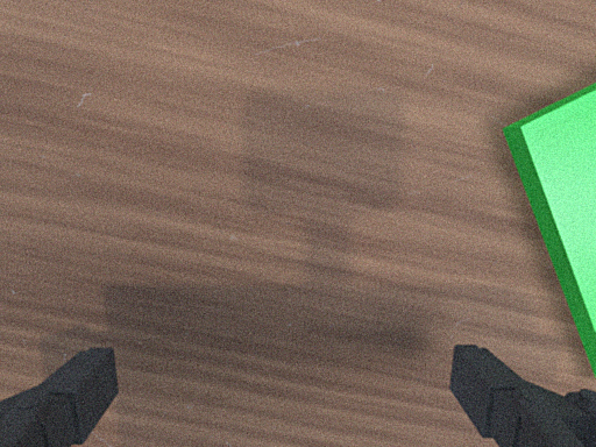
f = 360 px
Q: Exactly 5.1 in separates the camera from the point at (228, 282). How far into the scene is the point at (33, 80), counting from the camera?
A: That's 4.5 in.
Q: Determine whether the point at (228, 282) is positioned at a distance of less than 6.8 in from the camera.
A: Yes
